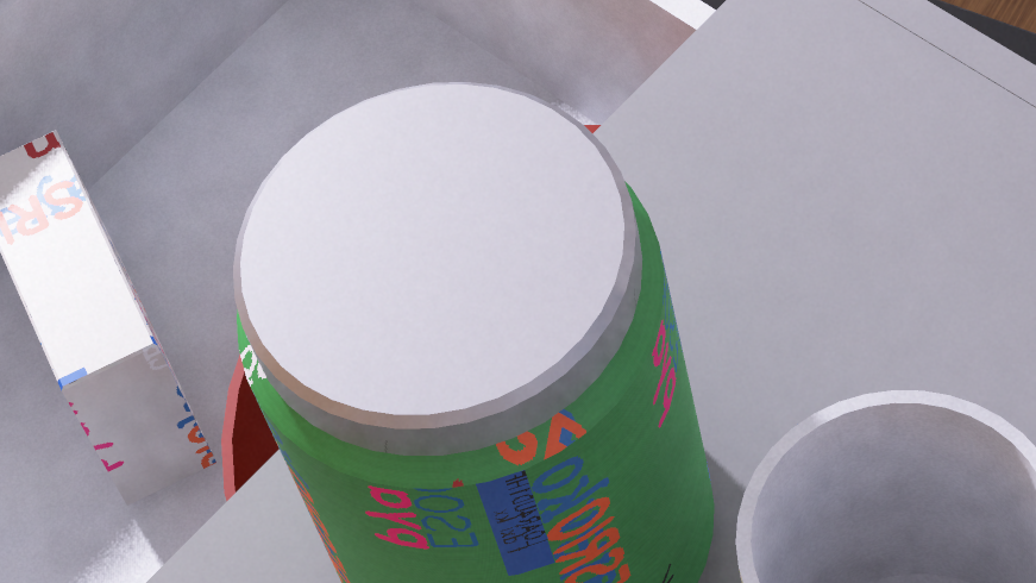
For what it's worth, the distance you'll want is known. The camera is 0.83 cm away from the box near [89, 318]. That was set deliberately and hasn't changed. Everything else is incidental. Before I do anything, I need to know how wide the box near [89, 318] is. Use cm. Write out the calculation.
0.83 cm can't be right, so I'll go by the picture.
Distance from the camera: about 82.9 cm
Edges: (41, 341), (136, 296)
Apparent size = sqrt((136 - 41)^2 + (341 - 296)^2) = 105 px
Focal length: about 3030 px
Actual size = distance from the camera * apparent size / focal length = 82.9 * 105 / 3030 = 2.9 cm
